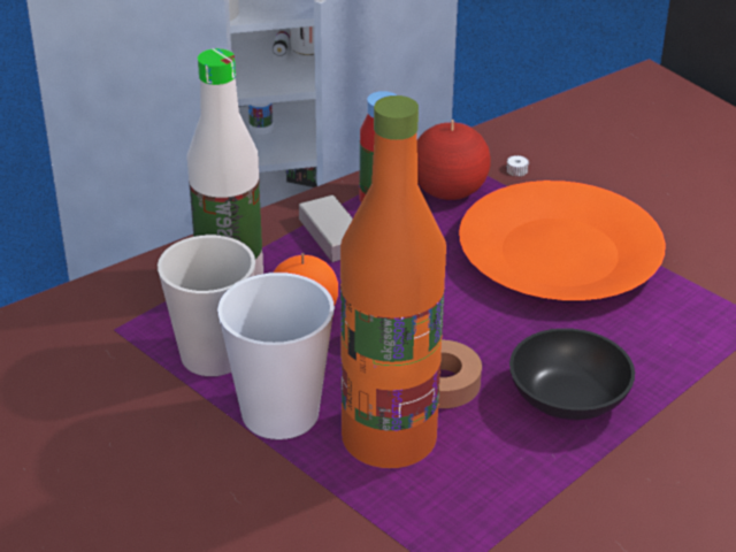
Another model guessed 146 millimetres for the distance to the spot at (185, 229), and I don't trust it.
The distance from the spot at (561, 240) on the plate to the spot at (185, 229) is 1238 millimetres.
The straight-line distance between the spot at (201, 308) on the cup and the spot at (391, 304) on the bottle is 196 millimetres.
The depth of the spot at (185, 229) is 2467 millimetres.
